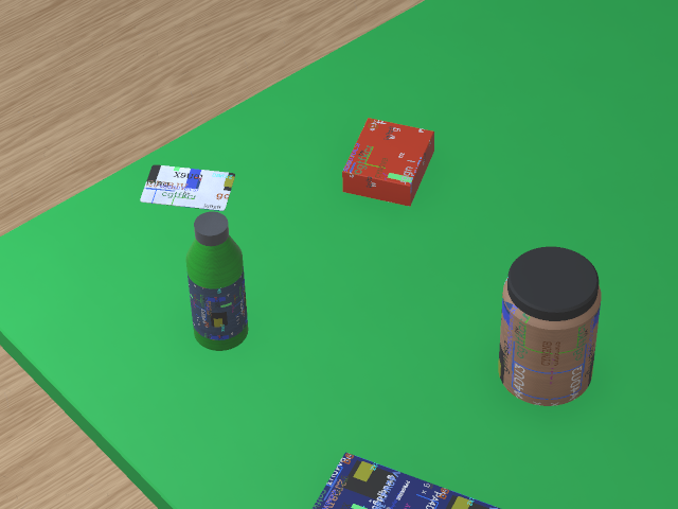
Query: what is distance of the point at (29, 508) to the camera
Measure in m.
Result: Roughly 2.59m from the viewpoint.
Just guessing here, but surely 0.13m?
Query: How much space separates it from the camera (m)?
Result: Estimated at 2.59m.
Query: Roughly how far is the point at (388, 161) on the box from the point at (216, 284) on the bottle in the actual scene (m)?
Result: Looks like 0.27m.
